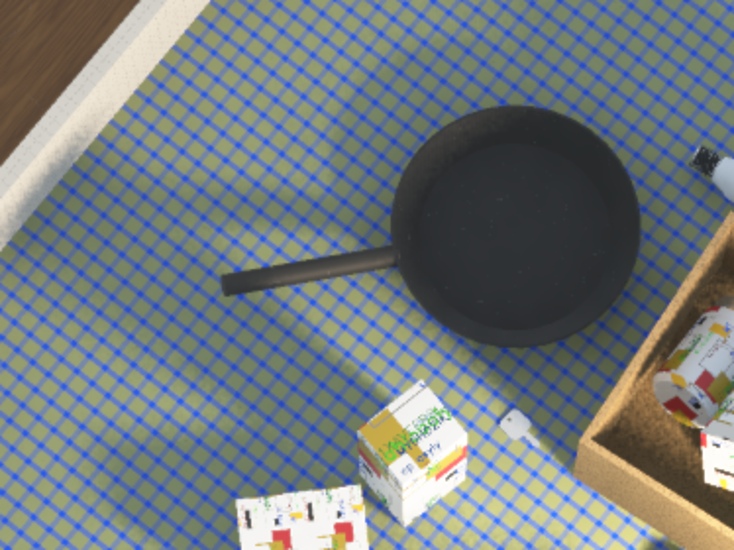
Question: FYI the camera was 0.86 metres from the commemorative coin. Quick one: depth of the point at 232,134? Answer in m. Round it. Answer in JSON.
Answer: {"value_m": 4.3}

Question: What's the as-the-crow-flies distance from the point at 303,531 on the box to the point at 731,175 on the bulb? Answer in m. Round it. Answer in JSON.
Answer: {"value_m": 0.5}

